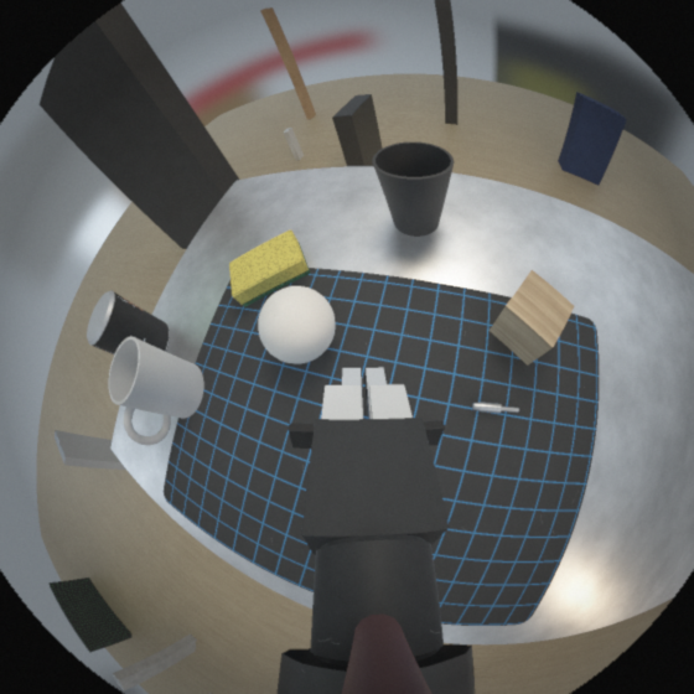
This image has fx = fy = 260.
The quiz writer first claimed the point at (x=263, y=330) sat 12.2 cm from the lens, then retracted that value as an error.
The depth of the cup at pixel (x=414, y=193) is 19.8 cm.
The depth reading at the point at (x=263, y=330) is 19.3 cm.
